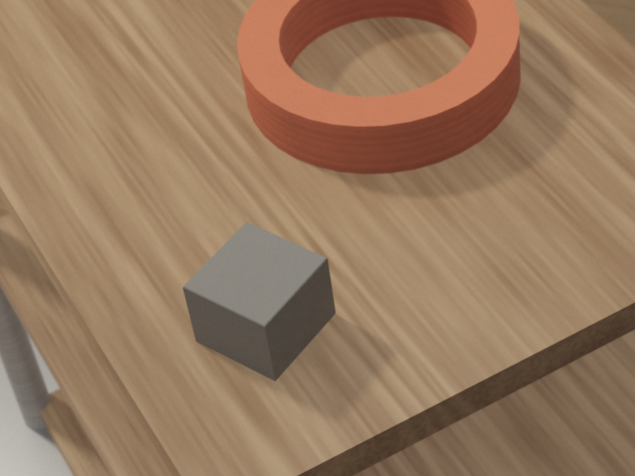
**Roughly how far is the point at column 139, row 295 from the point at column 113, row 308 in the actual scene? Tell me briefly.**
approx 1 cm

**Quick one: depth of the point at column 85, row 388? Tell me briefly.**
It's roughly 74.6 cm from the lens.

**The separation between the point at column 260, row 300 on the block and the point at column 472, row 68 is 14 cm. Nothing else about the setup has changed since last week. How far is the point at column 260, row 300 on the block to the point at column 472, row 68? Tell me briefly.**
14 cm

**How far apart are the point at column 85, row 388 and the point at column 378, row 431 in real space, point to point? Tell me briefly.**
I get 24.2 cm.

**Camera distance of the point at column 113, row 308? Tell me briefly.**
61.7 cm.

